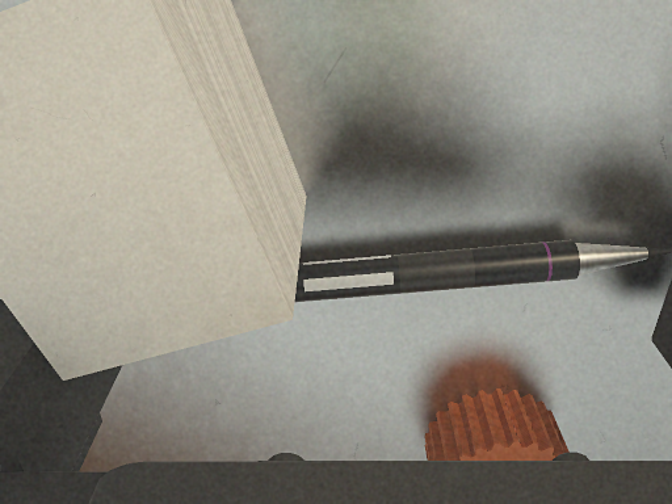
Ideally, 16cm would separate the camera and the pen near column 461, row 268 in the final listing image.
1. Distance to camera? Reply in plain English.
Its depth is about 11.4cm.
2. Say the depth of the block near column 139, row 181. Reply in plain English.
It's roughly 6.9cm from the lens.
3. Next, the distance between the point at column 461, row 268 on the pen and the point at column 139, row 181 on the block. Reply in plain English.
Estimated: 6.7cm.
